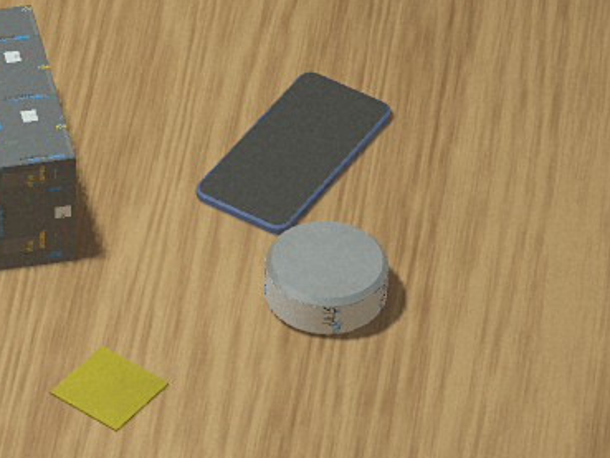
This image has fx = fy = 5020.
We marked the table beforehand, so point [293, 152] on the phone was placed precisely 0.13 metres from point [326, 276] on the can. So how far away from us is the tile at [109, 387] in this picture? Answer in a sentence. The camera is 2.82 metres from the tile at [109, 387].
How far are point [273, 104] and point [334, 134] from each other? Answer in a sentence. It comes to 0.04 metres.
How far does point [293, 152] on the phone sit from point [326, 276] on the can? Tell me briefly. Straight line: 0.13 metres.
